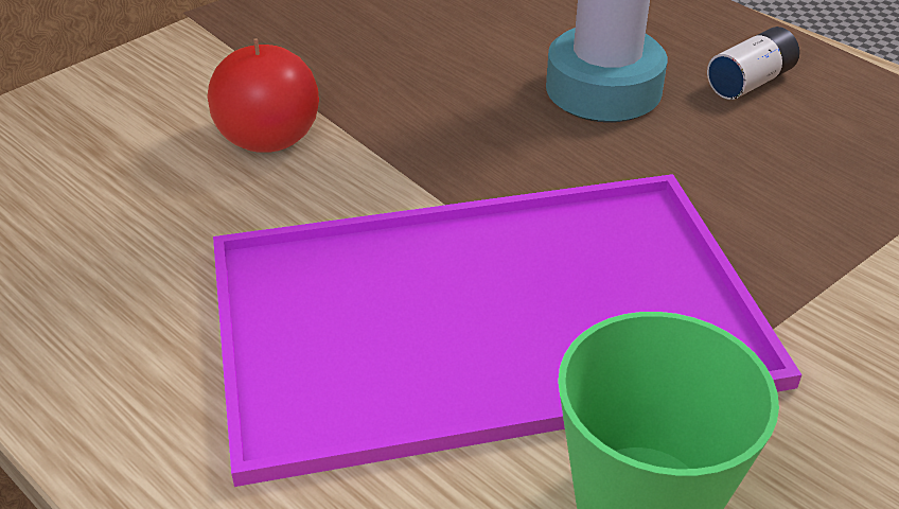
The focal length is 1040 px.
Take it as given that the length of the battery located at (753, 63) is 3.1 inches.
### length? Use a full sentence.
Along its longest axis, the battery located at (753, 63) measures 3.1 inches.

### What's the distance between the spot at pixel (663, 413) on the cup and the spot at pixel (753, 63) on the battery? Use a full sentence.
Measured point to point, the spot at pixel (663, 413) on the cup and the spot at pixel (753, 63) on the battery are 14.8 inches apart.

